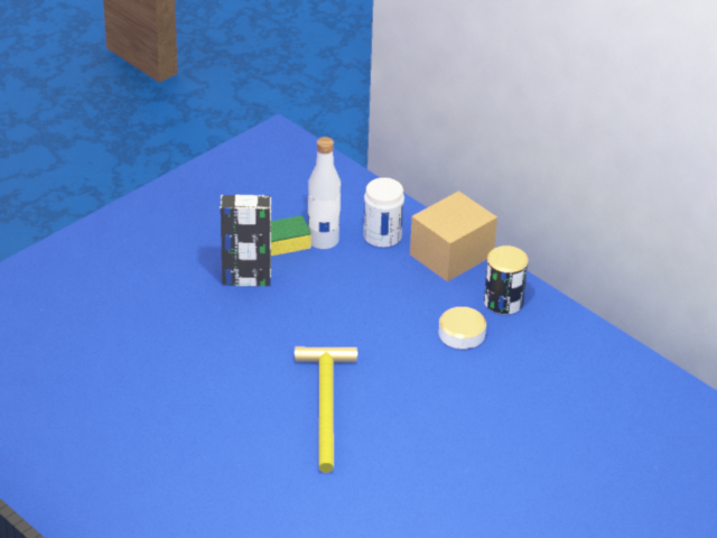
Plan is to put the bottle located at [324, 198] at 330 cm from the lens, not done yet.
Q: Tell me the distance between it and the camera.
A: 372 cm
